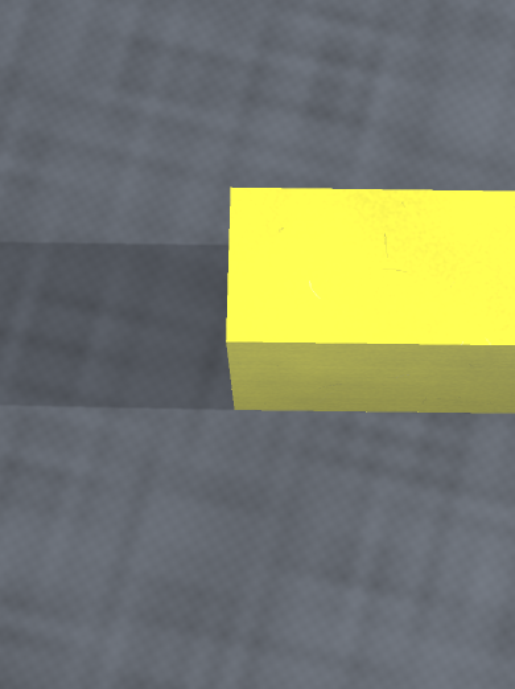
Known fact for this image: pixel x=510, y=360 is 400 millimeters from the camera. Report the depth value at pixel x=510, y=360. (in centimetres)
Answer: 40 cm
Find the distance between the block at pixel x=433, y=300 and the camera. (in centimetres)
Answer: 39.6 cm
